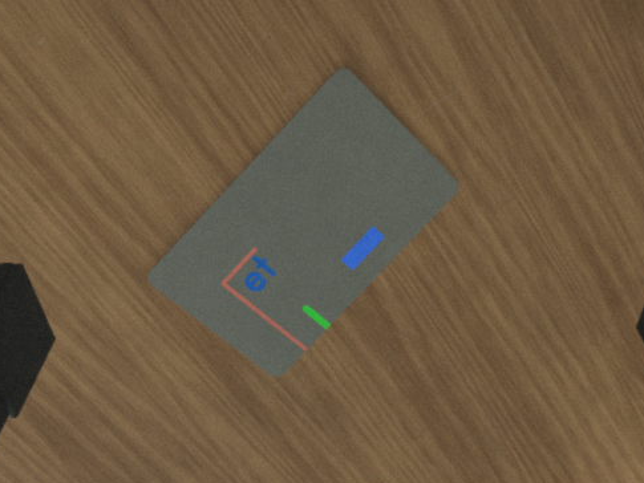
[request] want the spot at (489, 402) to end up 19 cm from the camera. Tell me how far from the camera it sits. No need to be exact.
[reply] ~22 cm.
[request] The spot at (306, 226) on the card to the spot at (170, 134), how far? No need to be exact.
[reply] ~5 cm.
